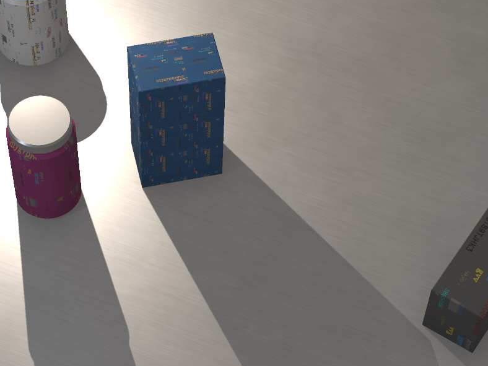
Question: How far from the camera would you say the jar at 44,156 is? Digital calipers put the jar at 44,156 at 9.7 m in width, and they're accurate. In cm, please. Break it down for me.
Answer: 9.7 m can't be right, so I'll go by the picture.
Actual size ~ 7.4 cm
Edge pixels: (9, 161), (77, 152)
Apparent size = sqrt((77 - 9)**2 + (161 - 152)**2) = 69 px
Focal length ~ 1590 px
Distance = focal length * actual size / apparent size = 1590 * 7.4 / 69 = 170.5 cm
